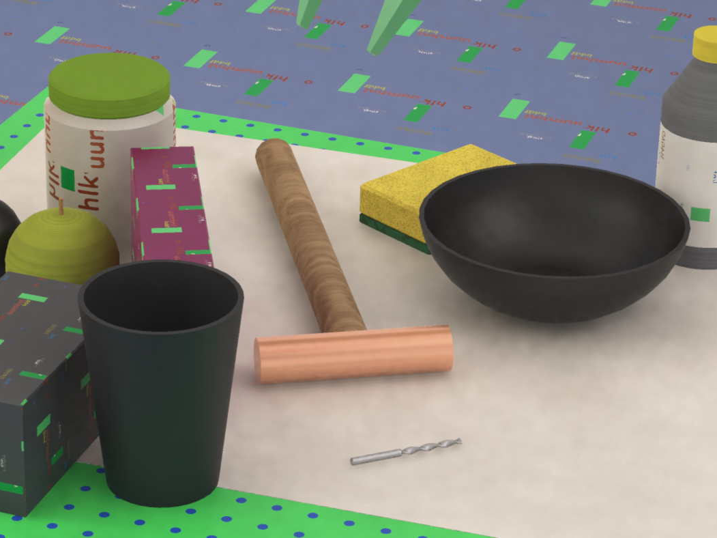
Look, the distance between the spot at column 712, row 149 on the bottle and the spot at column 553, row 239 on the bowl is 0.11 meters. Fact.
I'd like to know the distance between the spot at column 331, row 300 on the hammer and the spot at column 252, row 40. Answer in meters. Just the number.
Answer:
2.79
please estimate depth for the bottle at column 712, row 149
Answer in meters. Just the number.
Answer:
1.57
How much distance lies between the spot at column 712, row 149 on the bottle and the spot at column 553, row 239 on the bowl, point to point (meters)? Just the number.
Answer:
0.11
